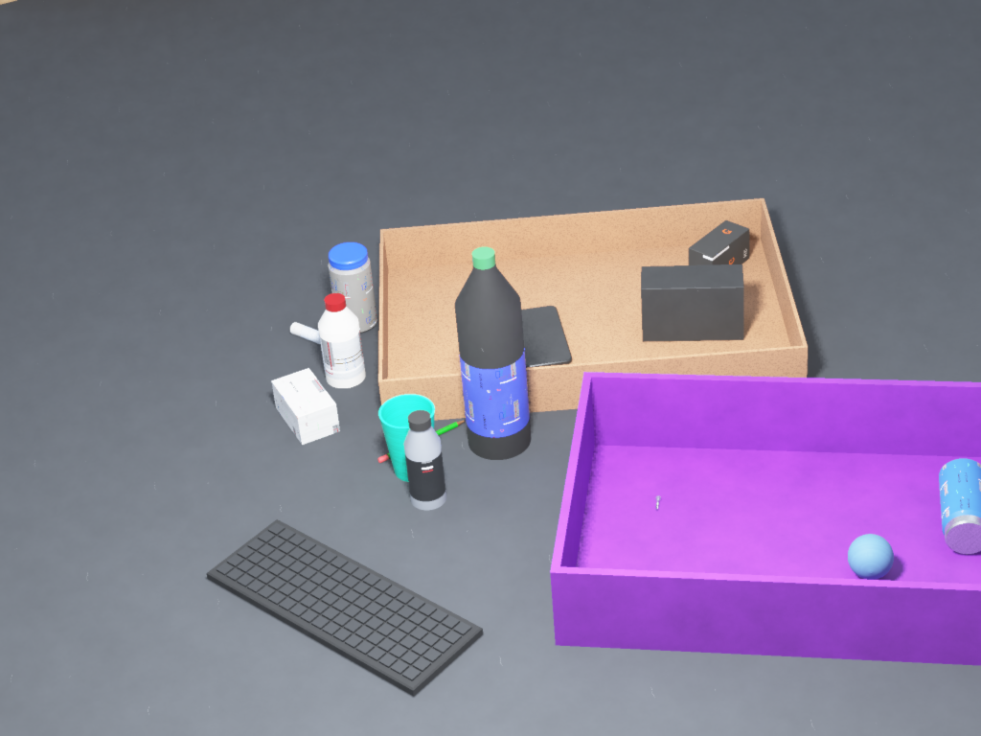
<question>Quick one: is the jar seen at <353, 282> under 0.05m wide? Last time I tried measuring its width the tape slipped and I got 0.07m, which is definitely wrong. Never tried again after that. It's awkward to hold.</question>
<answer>no</answer>
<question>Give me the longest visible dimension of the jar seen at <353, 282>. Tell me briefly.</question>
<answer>Estimated 0.11m.</answer>
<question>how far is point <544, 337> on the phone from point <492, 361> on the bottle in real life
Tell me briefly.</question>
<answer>Close to 0.32m.</answer>
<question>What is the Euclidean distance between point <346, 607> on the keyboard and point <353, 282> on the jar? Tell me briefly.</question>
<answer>Roughly 0.62m in a straight line.</answer>
